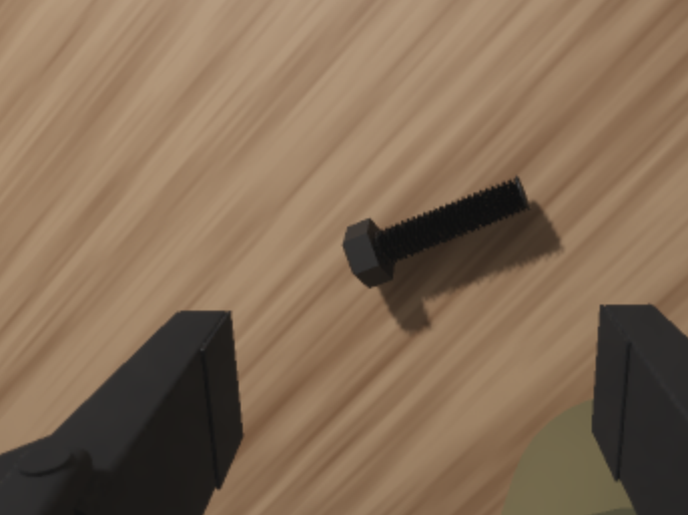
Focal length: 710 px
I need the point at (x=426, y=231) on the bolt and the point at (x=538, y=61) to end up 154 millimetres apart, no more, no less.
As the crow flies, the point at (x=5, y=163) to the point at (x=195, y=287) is 92 millimetres.
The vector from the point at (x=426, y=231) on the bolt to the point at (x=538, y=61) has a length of 65 millimetres.
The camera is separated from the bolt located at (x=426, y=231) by 221 millimetres.
